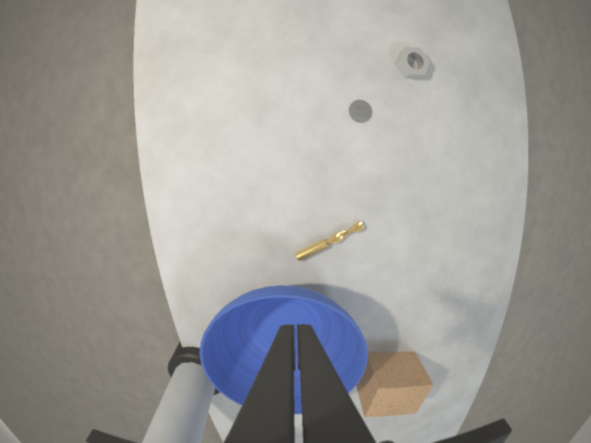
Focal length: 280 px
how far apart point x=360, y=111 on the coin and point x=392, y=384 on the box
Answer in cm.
32.4
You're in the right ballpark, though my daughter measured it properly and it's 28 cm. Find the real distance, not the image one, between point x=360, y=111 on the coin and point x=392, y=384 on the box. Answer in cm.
28
